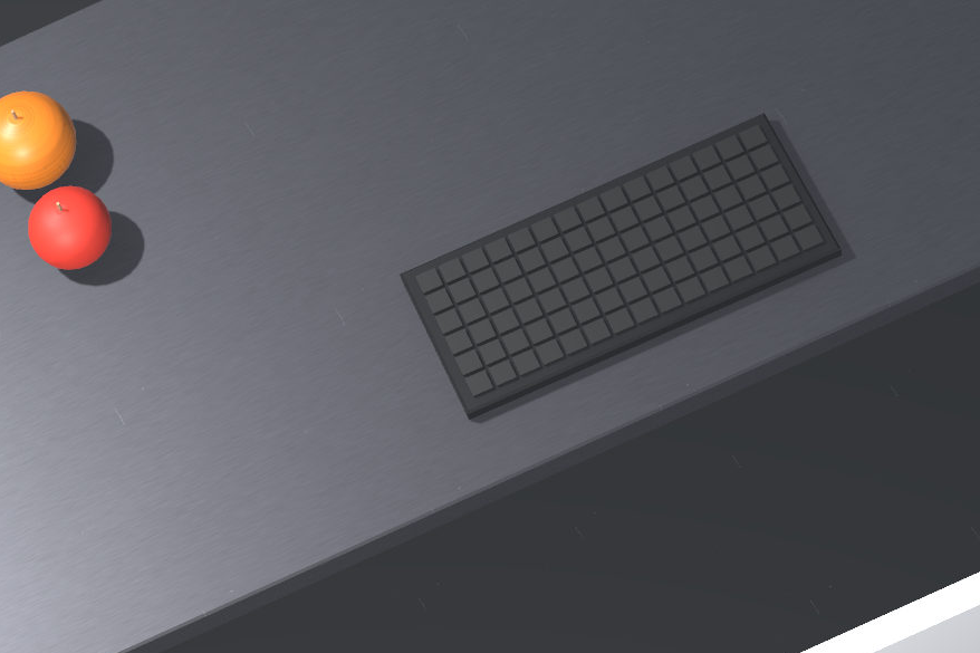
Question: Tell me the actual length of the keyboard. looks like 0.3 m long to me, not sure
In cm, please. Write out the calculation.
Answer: Depth ≈ 233.0 cm
Edge pixels: (434, 347), (803, 184)
Span in pixels = √((803 − 434)² + (347 − 184)²) = 403 px
Focal length ≈ 3120 px
Physical span = depth × span in pixels ÷ focal length = 233.0 × 403 ÷ 3120 = 30.1 cm
